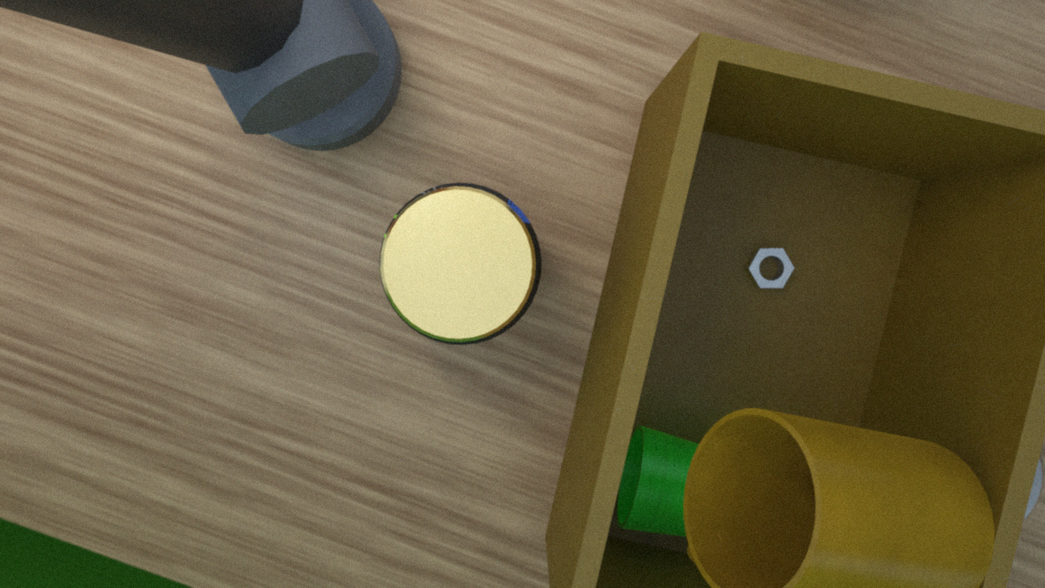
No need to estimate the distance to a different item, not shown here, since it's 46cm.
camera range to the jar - 42.8cm.
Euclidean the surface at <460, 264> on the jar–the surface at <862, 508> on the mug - 22cm.
